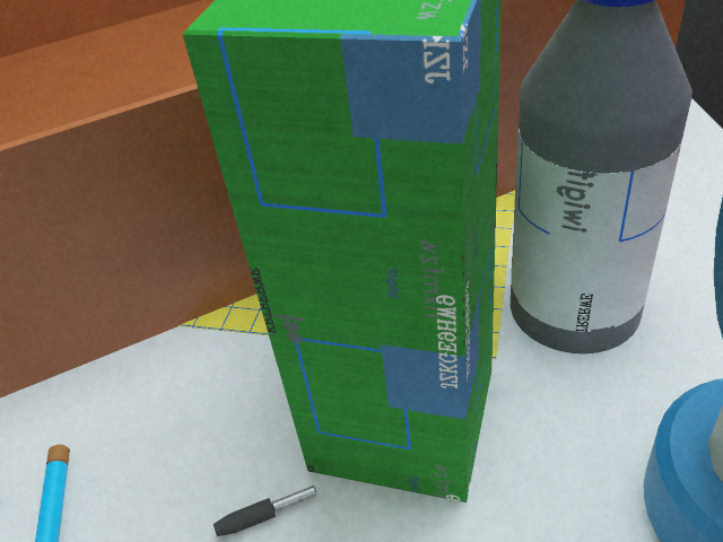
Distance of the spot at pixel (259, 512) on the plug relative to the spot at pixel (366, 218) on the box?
0.143 m
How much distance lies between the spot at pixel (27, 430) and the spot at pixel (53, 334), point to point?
0.044 m
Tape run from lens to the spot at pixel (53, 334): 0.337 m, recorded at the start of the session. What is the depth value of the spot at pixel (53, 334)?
0.337 m
